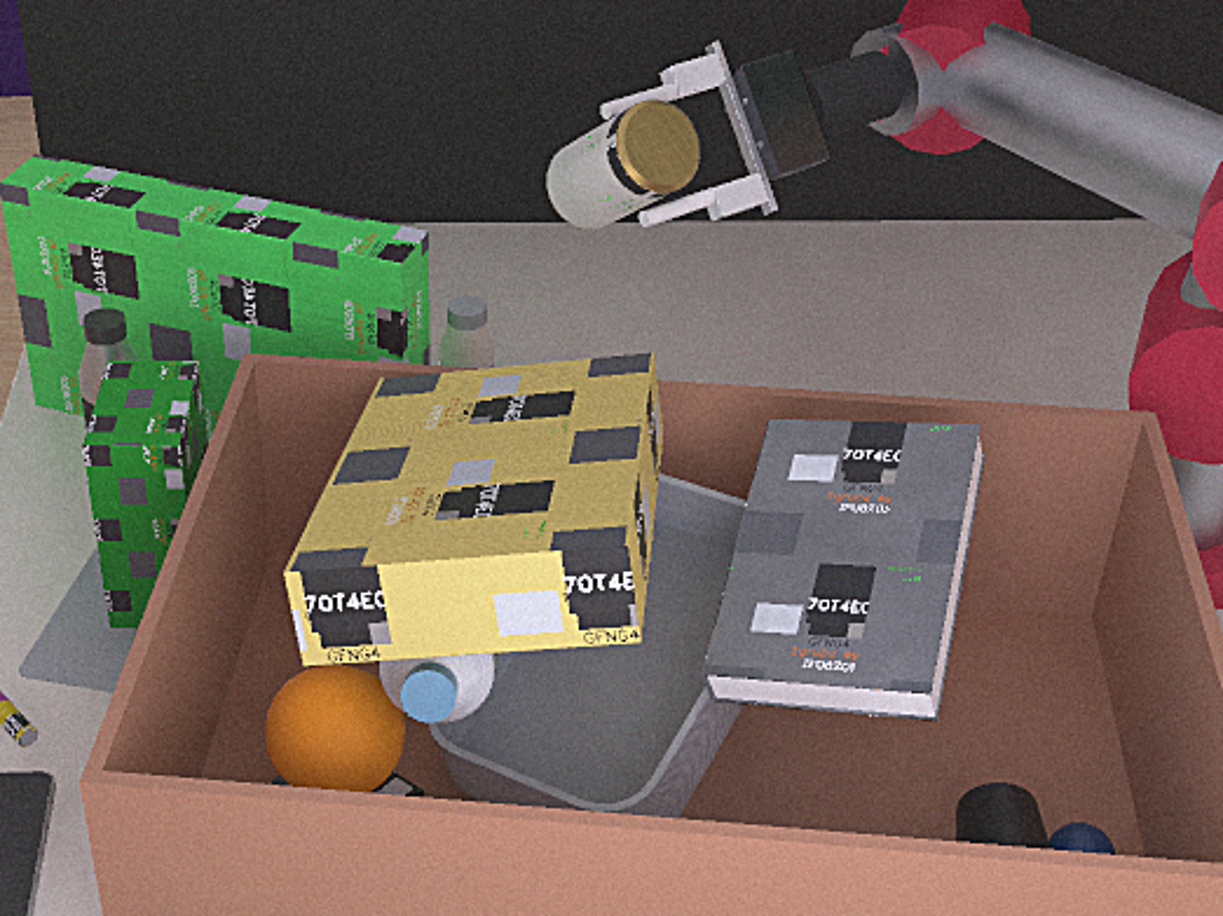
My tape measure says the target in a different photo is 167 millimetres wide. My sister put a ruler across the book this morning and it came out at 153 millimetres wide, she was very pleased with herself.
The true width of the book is 153 millimetres.
